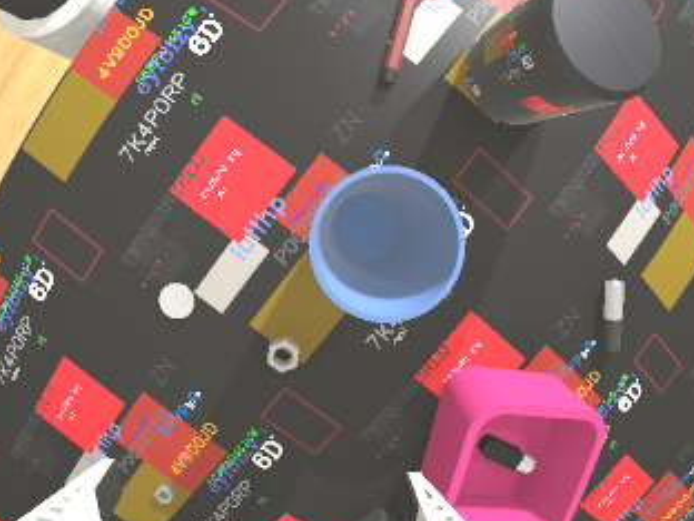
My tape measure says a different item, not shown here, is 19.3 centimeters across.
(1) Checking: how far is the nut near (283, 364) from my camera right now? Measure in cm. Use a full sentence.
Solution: The distance from the camera to the nut near (283, 364) is 31.7 centimeters.
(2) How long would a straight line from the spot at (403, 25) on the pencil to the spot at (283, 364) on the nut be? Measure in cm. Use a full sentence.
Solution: Going straight from the spot at (403, 25) on the pencil to the spot at (283, 364) on the nut covers 23 centimeters.
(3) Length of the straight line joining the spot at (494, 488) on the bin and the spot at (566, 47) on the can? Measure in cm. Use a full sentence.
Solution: The 3D distance between the spot at (494, 488) on the bin and the spot at (566, 47) on the can comes to 31.1 centimeters.
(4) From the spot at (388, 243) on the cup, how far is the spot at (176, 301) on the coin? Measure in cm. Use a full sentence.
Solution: A straight line from the spot at (388, 243) on the cup to the spot at (176, 301) on the coin would be 14.2 centimeters long.
